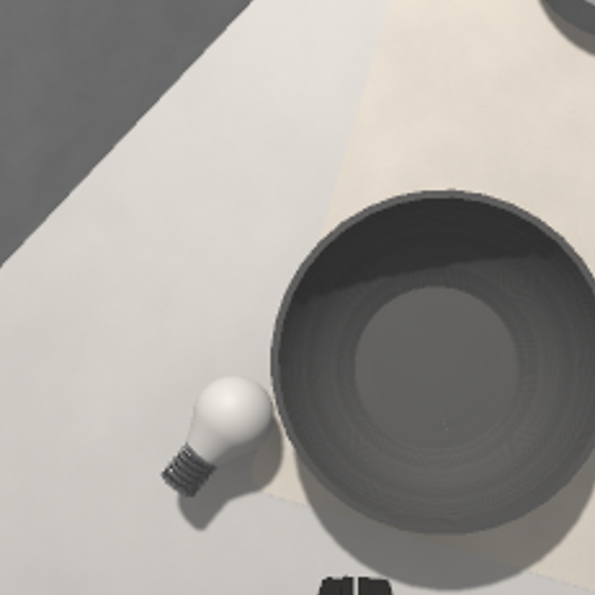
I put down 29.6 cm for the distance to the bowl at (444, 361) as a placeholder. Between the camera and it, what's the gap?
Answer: 26.6 cm
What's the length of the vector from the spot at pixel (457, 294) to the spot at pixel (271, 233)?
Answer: 8.6 cm
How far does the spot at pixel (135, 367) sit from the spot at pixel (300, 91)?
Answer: 14.2 cm
